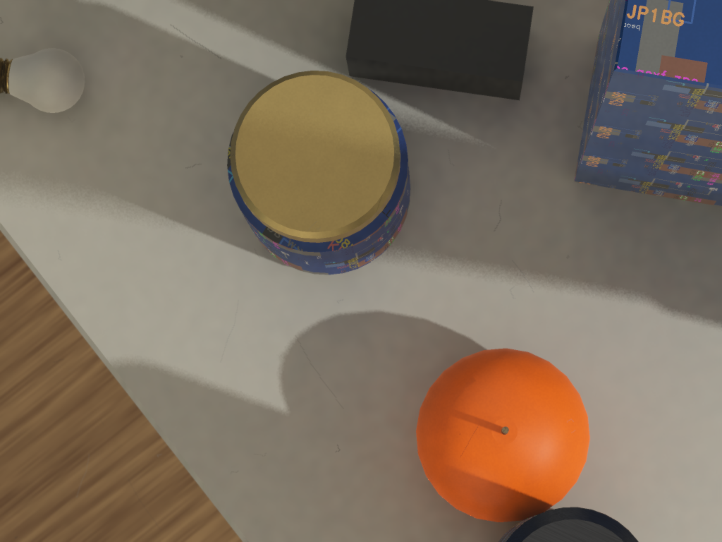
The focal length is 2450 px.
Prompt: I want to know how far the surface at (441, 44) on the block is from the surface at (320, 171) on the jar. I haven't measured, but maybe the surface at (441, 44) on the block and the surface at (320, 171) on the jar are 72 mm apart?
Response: 92 mm

